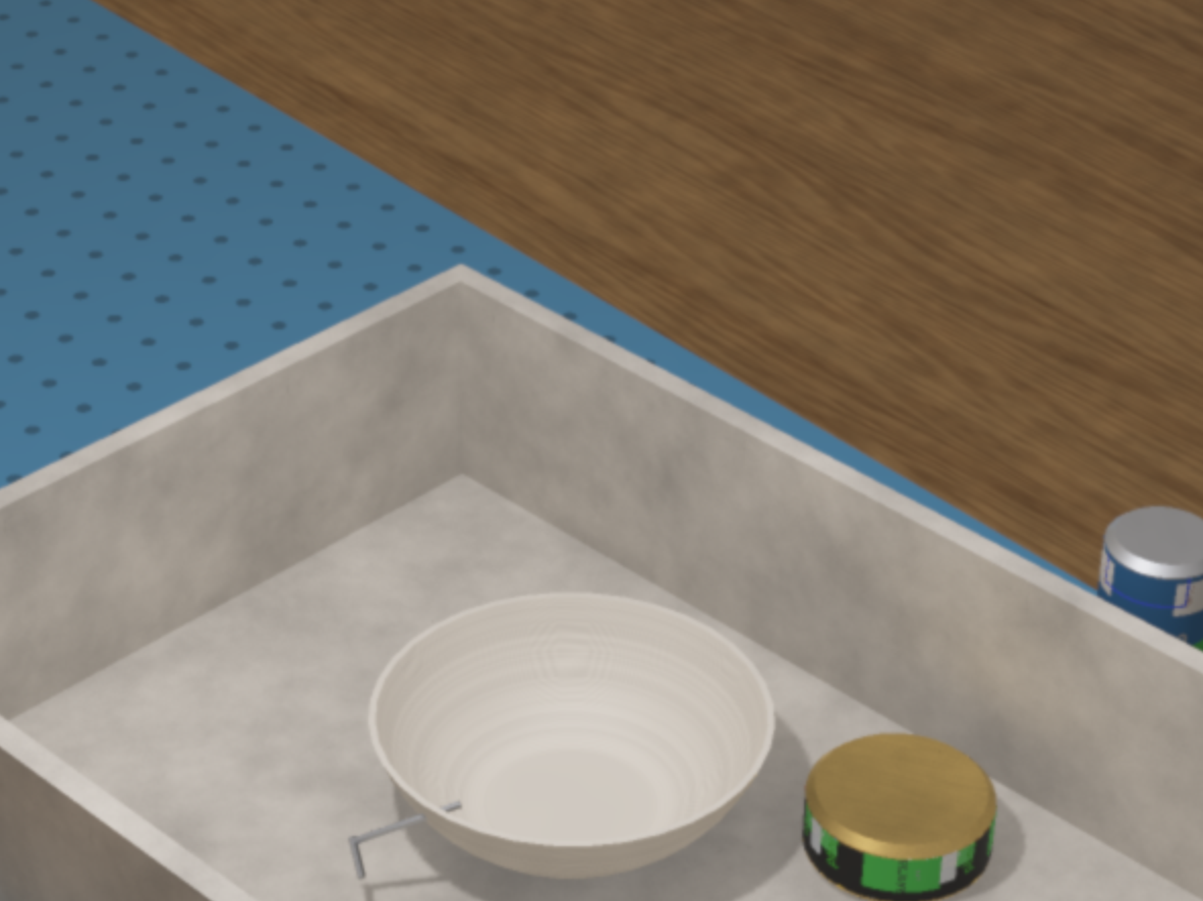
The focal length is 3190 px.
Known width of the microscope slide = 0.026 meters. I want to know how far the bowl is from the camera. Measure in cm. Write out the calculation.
True span ≈ 17.8 cm
Edges: (371, 735), (772, 735)
Apparent span = 772 − 371 = 401 px
Distance = focal length × true span / apparent span = 3190 × 17.8 / 401 = 141.6 cm
